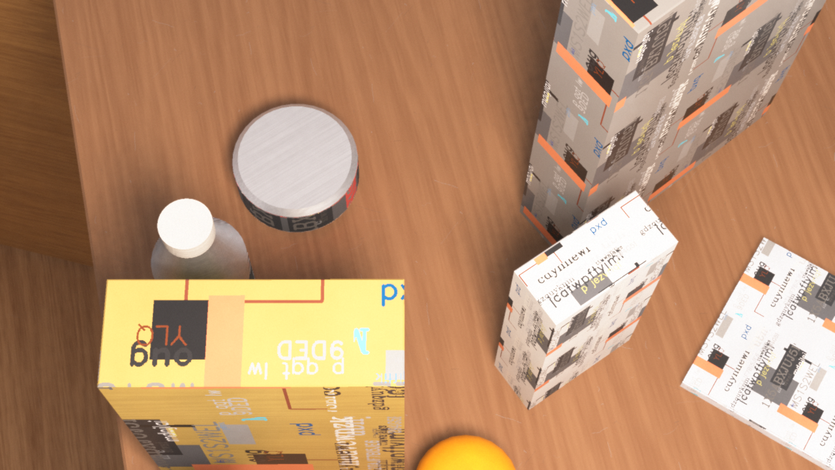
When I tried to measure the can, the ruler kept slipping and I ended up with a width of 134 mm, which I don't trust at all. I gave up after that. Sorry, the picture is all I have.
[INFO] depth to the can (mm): 903
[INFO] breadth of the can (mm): 83
